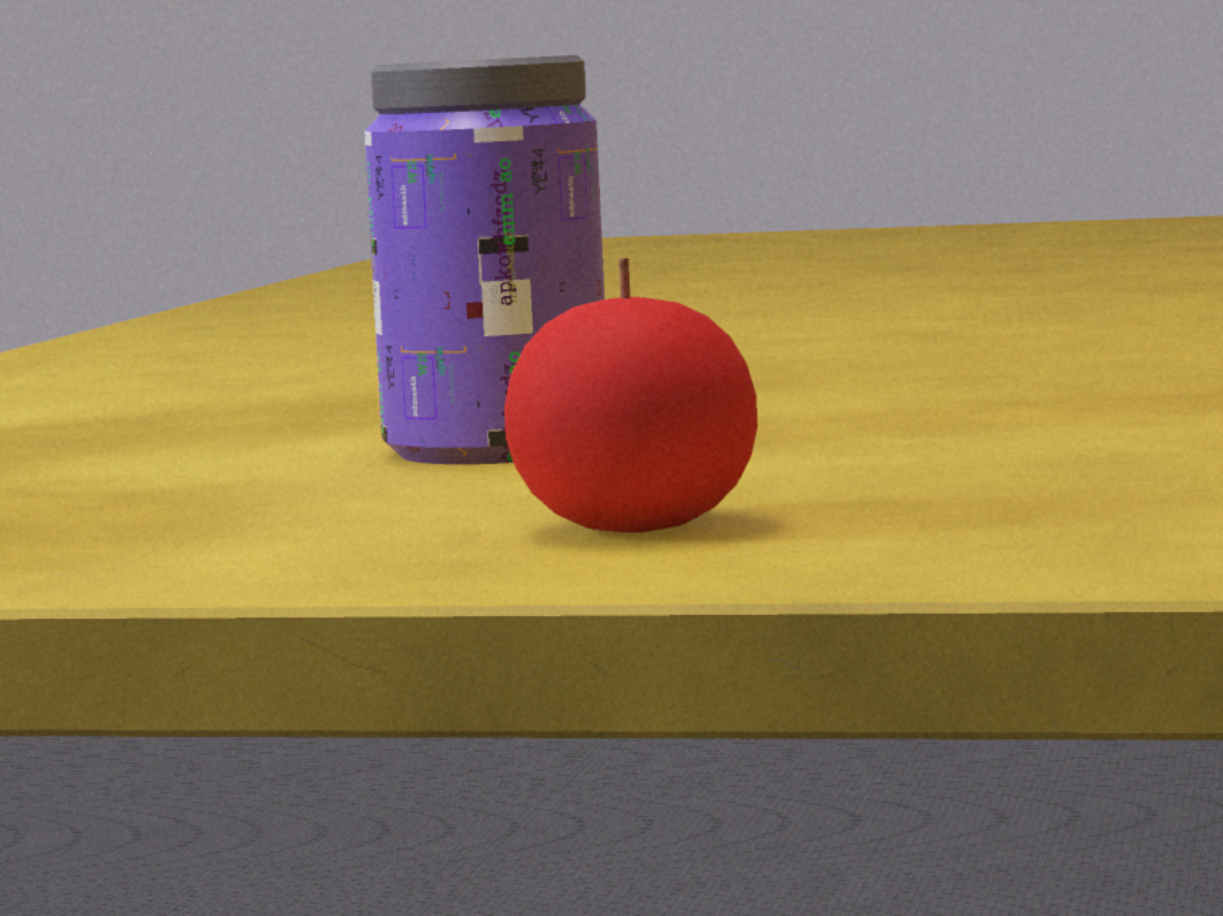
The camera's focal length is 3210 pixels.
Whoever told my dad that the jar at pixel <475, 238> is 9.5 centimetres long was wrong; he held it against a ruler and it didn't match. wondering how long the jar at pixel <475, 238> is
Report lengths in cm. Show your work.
Depth ≈ 95.4 cm
Endpoints: (477, 61), (497, 462)
Apparent size = √((497 − 477)² + (462 − 61)²) = 401 px
Physical size = depth × apparent size ÷ focal length = 95.4 × 401 ÷ 3210 = 11.9 cm
